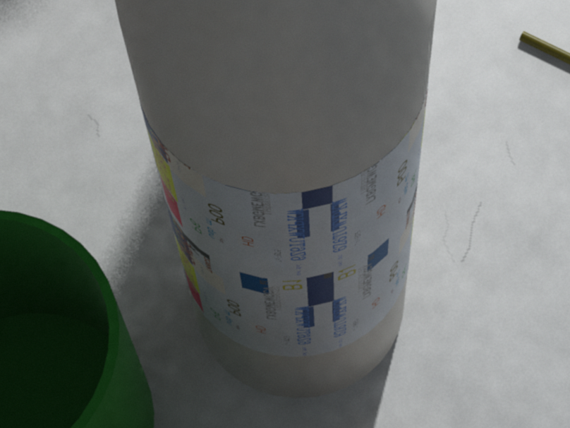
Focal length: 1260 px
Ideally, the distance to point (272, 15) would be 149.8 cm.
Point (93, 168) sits 48.7 cm from the camera.
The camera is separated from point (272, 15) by 26 cm.
